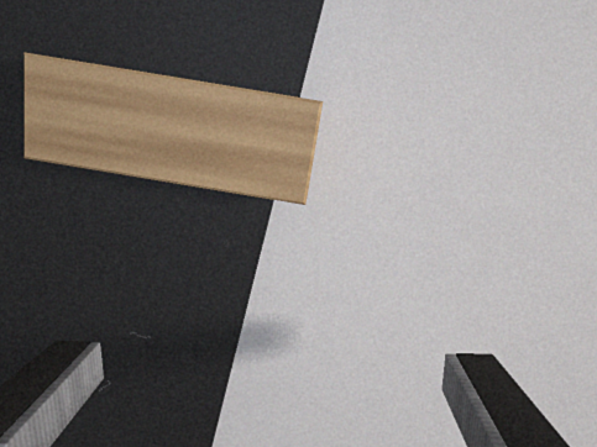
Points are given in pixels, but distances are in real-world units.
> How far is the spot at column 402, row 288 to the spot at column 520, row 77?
around 6.7 cm
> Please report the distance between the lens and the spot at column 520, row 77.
around 12 cm
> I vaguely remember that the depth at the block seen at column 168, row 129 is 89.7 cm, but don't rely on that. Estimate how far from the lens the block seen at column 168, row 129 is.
around 11.4 cm
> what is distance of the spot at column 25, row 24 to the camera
around 12.2 cm
